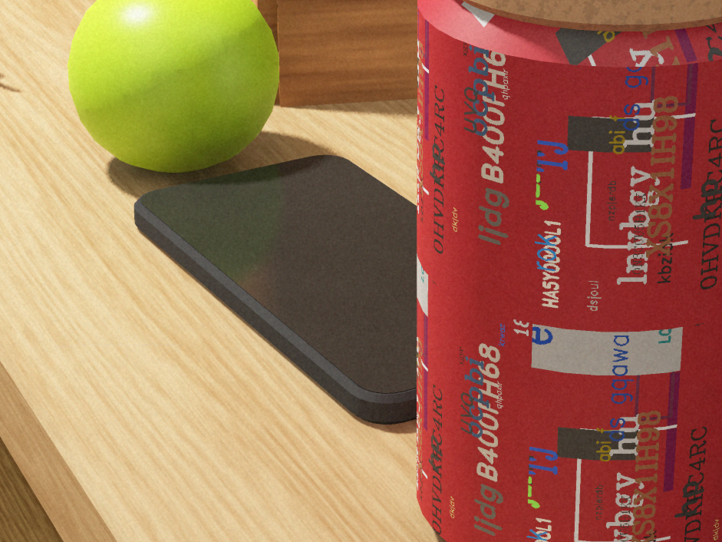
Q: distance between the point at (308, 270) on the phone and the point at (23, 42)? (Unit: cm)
23.4 cm.
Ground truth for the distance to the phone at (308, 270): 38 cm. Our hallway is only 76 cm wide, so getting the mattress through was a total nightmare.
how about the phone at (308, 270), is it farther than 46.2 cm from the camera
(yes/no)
No.
